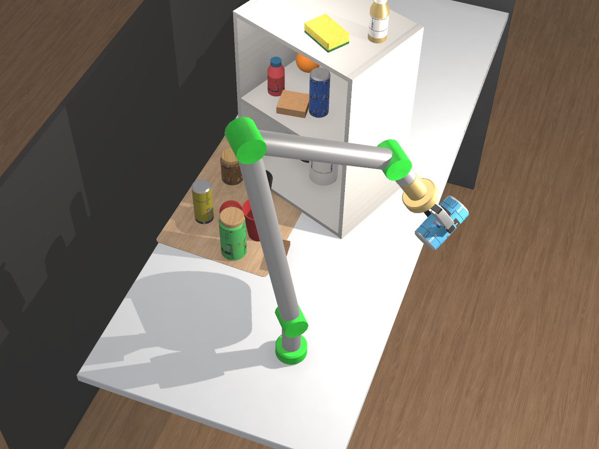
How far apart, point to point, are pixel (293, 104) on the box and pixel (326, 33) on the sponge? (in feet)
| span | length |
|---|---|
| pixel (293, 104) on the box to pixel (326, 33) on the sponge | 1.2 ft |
1.2
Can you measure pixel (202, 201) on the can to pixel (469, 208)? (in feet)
6.6
